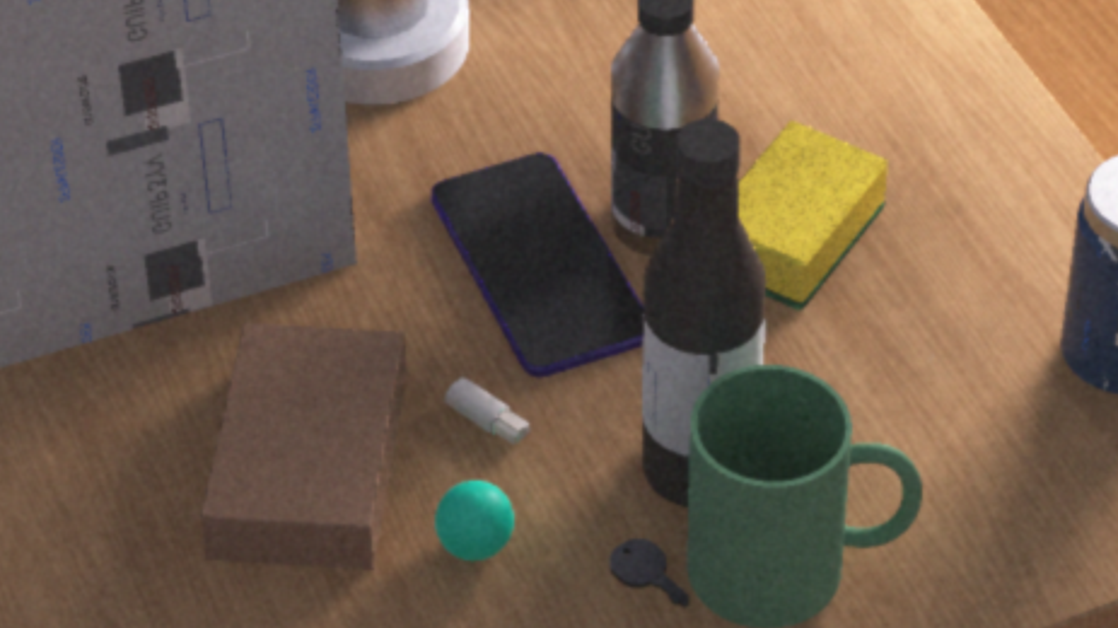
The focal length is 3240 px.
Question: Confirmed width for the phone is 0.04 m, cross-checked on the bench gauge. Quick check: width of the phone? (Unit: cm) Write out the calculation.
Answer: True size = 4.0 cm, as given
Answer: 4.0 cm
